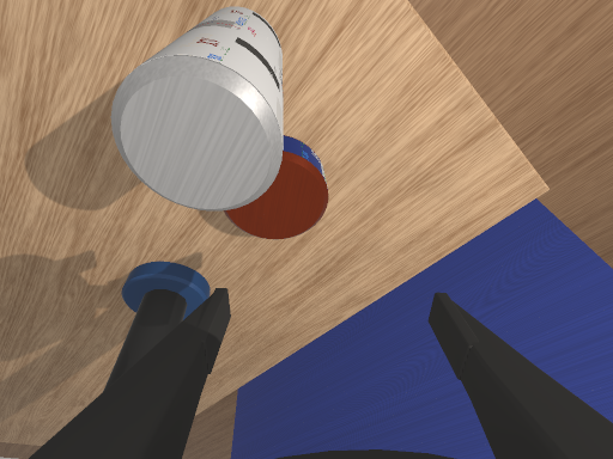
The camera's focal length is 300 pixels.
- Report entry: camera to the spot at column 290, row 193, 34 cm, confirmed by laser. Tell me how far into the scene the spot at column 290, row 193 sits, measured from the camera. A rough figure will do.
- The depth is 34 cm.
